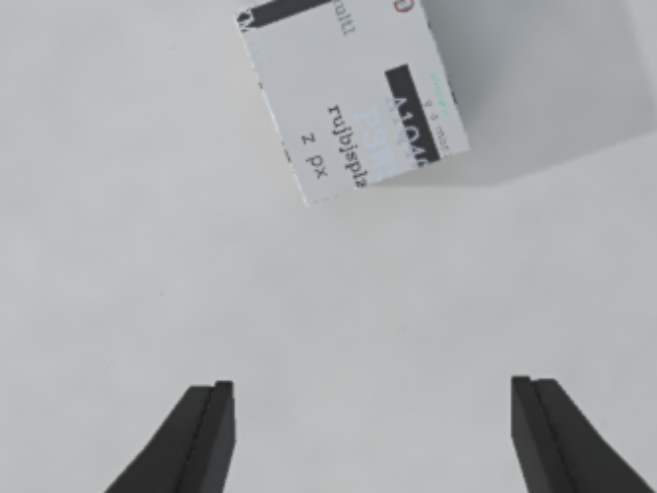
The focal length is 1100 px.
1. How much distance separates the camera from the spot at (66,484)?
About 50.8 cm.
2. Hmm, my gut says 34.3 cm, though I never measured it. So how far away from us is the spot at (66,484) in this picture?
I'd say 50.8 cm.
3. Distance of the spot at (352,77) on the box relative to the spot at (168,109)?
~8.6 cm
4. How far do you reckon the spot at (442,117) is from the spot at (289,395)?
Just about 14.9 cm.
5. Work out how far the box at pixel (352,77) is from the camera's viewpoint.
The depth is 41.5 cm.
